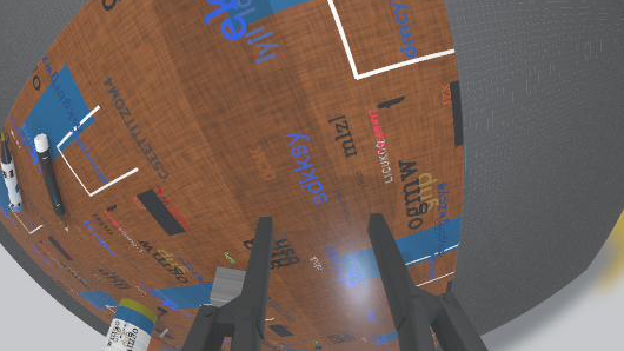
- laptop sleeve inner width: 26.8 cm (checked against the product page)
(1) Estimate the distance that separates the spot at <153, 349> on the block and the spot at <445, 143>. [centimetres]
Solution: 58.5cm
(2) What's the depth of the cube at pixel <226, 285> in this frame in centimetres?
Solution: 20.7cm
